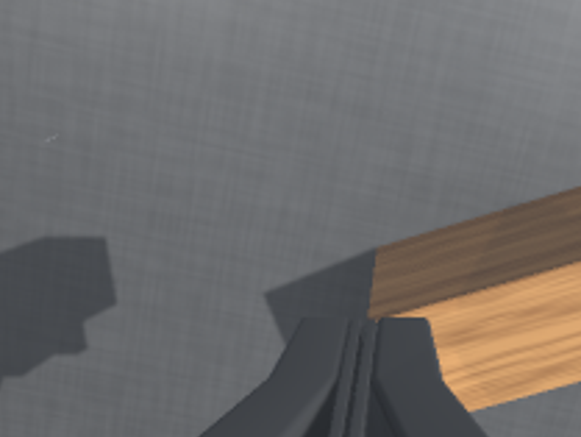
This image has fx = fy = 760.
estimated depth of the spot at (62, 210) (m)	0.271
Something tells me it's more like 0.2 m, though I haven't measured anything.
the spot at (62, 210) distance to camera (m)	0.271
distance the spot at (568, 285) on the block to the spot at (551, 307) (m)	0.008
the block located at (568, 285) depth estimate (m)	0.195
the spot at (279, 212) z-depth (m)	0.259
